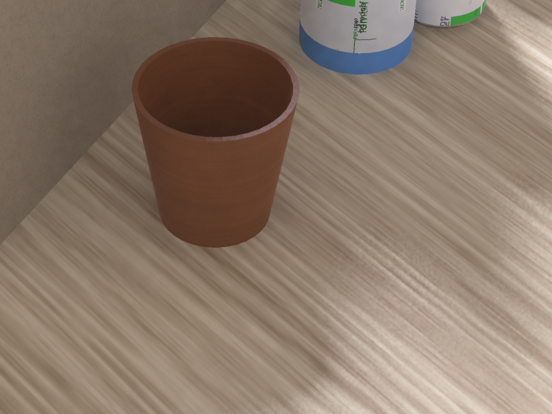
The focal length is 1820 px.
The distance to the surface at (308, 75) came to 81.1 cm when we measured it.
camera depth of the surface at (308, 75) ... 81.1 cm.
